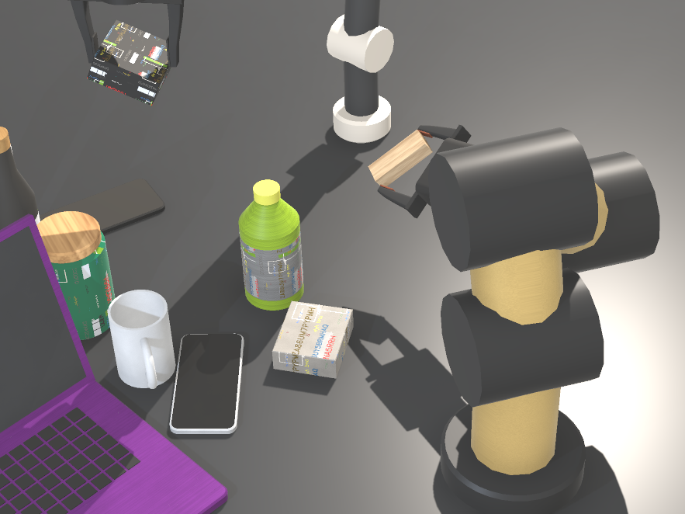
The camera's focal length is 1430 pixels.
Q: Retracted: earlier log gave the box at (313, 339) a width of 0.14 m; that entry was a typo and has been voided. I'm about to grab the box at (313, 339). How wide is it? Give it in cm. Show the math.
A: Distance ≈ 158.5 cm
Opposite edges: (279, 333), (347, 344)
Span in the image = √((347 − 279)² + (344 − 333)²) = 69 px
Real span = distance × span in the image ÷ focal length = 158.5 × 69 ÷ 1430 = 7.6 cm
